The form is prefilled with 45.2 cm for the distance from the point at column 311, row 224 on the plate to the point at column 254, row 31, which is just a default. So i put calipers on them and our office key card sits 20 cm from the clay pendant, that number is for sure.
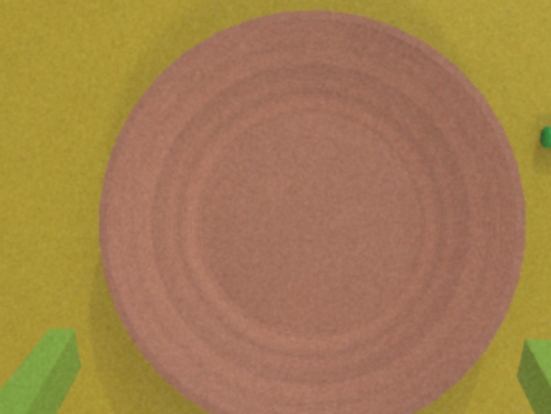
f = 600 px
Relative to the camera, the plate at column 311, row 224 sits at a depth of 23.1 cm.
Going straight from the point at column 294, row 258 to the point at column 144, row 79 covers 9.5 cm.
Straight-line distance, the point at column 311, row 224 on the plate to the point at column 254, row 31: 7.4 cm.
